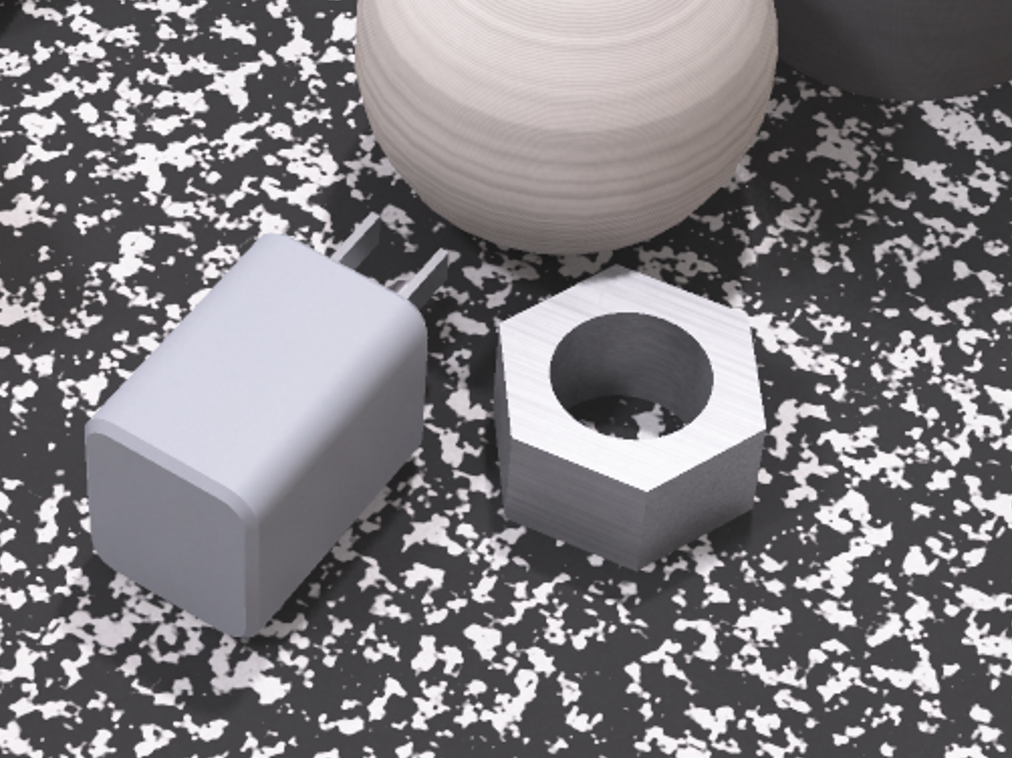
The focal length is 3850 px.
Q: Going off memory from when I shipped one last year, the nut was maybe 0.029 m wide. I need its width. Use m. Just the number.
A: 0.04
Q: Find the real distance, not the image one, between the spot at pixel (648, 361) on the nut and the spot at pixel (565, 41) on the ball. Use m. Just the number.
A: 0.055
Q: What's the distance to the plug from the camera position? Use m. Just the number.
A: 0.556
